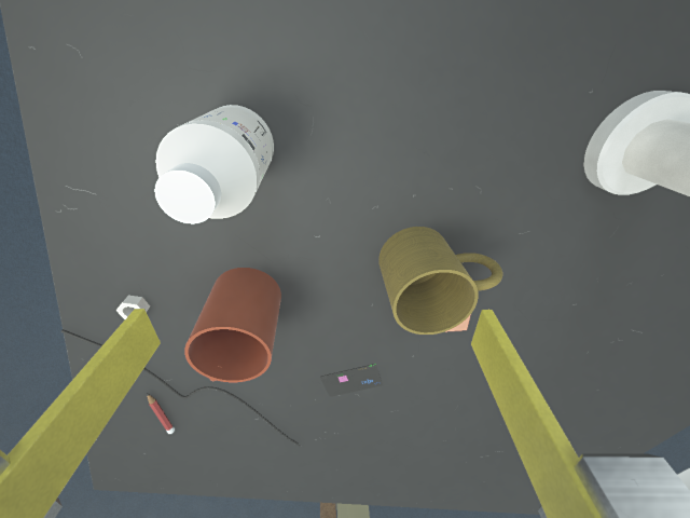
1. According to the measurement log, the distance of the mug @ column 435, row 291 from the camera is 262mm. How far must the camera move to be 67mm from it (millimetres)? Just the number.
195
